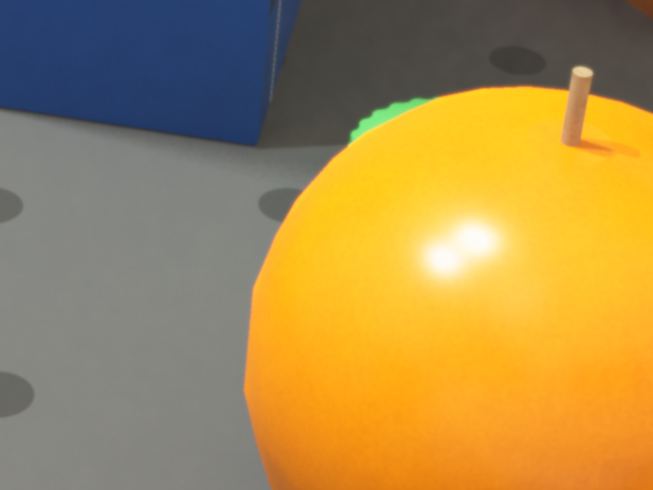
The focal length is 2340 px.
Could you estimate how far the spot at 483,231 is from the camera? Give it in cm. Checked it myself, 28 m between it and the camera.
That 28 m doesn't fit this picture. I'd estimate 28.2cm.
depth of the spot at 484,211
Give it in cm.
28.4cm
